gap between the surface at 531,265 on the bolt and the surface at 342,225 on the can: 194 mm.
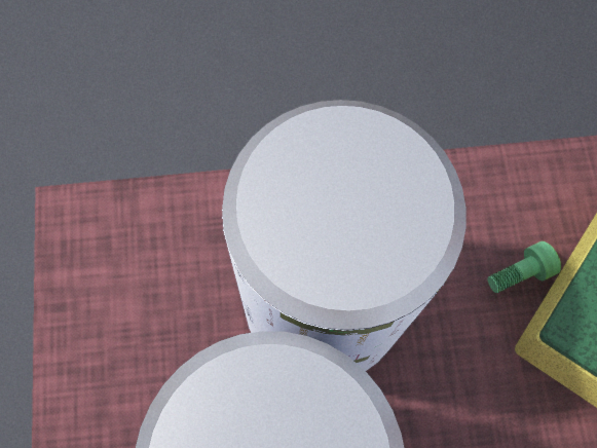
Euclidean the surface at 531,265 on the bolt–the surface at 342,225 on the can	194 mm
